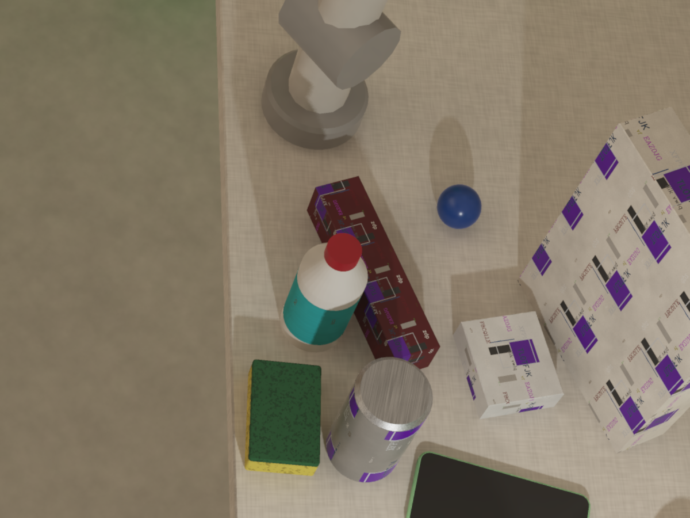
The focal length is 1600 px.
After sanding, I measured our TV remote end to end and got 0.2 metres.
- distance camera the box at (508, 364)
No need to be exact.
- The box at (508, 364) sits about 1.4 metres away.
